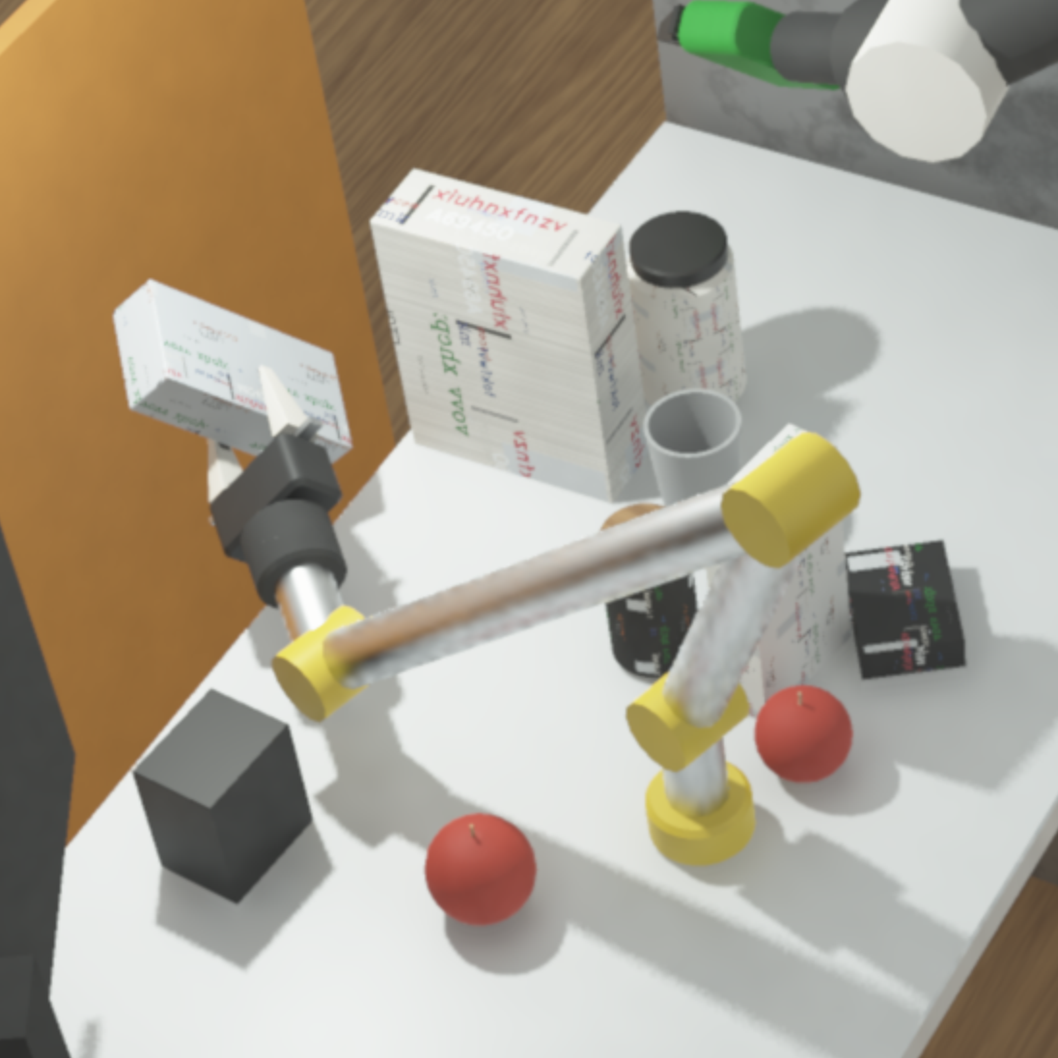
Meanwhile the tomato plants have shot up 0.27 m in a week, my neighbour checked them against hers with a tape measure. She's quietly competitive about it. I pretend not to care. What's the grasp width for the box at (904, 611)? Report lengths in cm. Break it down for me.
Depth ≈ 230.1 cm
Opposite edges: (850, 616), (955, 602)
Size in pixels = √((955 − 850)² + (616 − 602)²) = 106 px
Focal length ≈ 3470 px
Actual size = depth × size in pixels ÷ focal length = 230.1 × 106 ÷ 3470 = 7.0 cm
